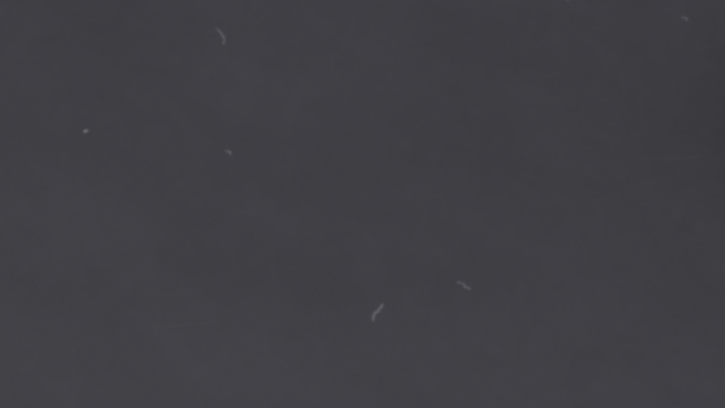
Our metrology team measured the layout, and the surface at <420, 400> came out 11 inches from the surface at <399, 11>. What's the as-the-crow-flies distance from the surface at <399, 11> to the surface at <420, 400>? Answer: 11 inches
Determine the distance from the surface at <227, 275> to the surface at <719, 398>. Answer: ~9 inches
